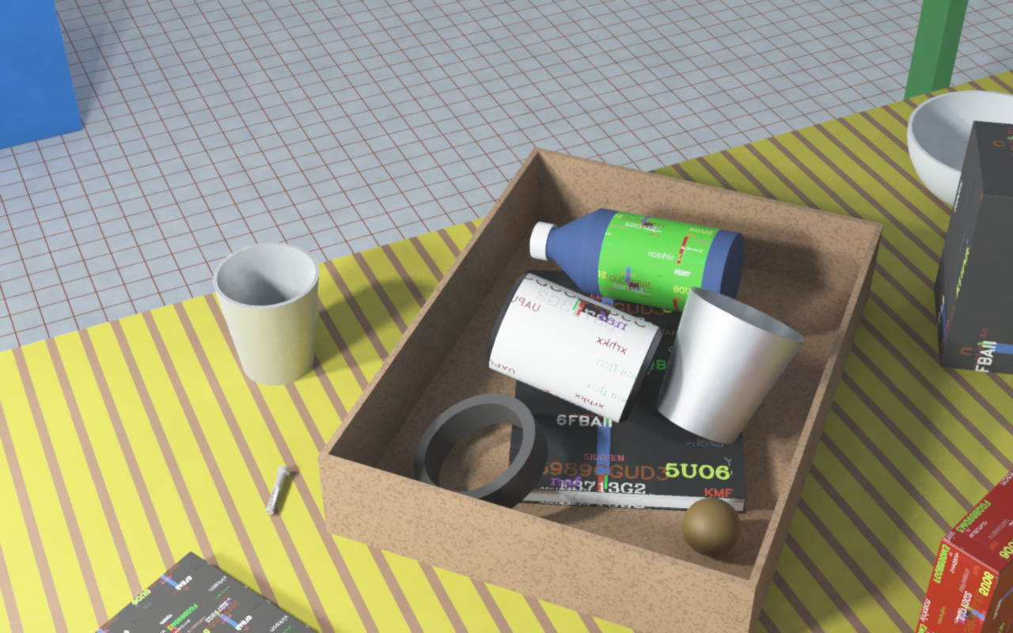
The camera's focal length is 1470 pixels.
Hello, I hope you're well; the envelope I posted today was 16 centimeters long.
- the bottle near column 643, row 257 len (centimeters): 17
